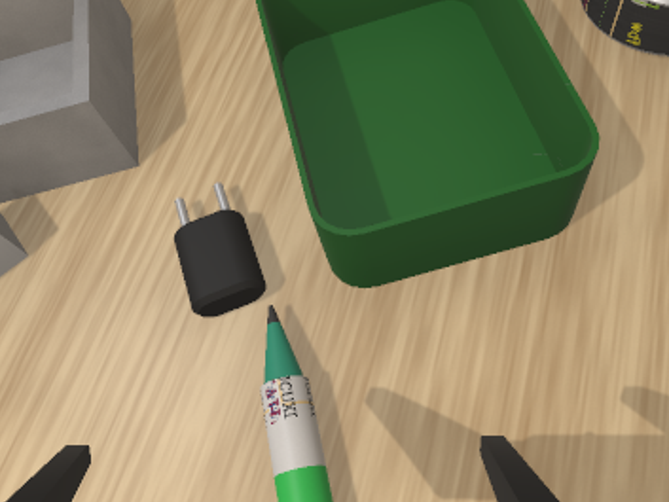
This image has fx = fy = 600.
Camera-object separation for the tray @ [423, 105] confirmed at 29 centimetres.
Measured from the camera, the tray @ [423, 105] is 29 centimetres away.
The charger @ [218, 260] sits 25 centimetres from the camera.
